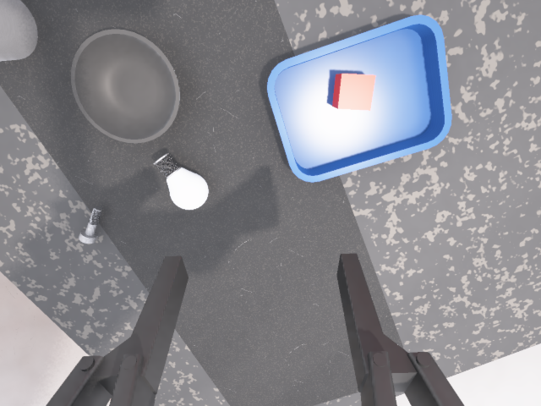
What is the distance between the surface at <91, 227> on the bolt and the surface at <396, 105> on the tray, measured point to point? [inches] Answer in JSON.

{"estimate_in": 12}

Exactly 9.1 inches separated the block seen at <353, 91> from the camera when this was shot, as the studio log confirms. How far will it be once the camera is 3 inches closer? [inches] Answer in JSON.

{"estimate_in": 6.1}

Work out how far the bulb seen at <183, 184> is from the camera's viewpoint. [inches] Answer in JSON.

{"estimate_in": 10.2}

